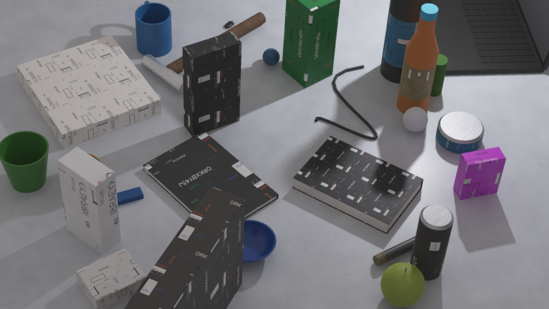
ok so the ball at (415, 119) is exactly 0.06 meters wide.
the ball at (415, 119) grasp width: 0.06 meters
